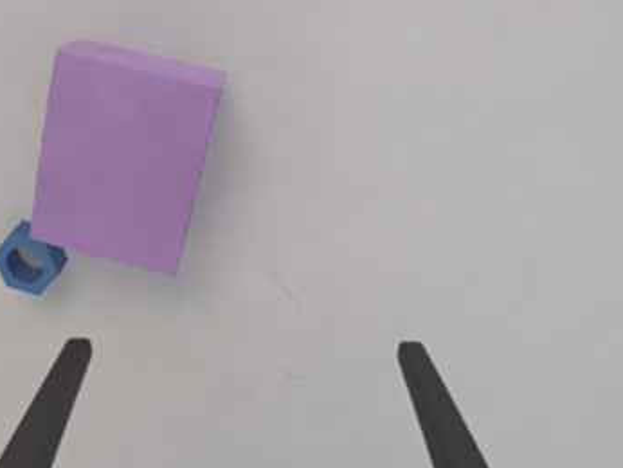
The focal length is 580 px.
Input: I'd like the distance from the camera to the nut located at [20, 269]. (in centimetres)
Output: 21.7cm.
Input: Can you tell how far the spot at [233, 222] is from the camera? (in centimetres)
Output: 22.3cm.
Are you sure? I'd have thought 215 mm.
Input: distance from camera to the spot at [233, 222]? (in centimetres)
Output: 22.3cm.
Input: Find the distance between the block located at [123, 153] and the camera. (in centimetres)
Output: 17.6cm.
